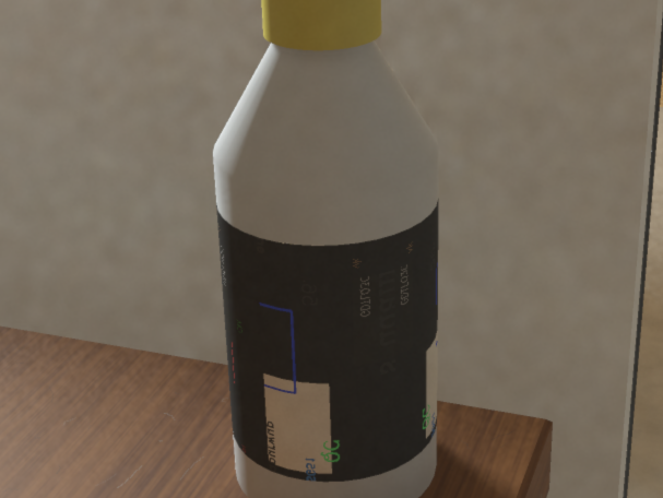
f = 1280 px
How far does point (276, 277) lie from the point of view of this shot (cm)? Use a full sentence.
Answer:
The camera sees point (276, 277) at a depth of 32.6 centimeters.
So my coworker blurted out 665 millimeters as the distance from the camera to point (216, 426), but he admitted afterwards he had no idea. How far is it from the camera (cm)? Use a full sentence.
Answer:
The camera is separated from point (216, 426) by 40.2 centimeters.
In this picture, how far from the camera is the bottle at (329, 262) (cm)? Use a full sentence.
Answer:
In camera coordinates, the bottle at (329, 262) has a depth of 32 centimeters.
